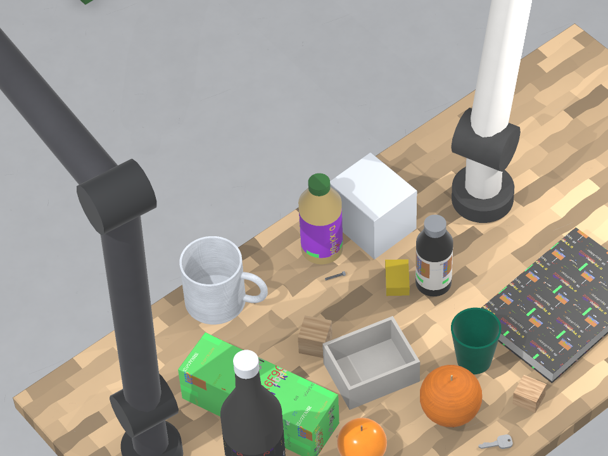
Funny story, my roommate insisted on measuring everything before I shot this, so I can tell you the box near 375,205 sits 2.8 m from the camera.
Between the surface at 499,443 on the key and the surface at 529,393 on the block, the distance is 0.08 m.
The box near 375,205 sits 2.8 m from the camera.
